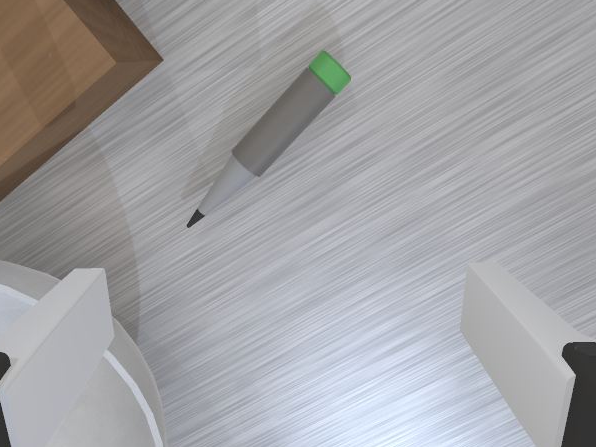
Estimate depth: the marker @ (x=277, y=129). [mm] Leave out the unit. 198
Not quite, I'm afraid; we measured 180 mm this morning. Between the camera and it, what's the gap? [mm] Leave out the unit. 180
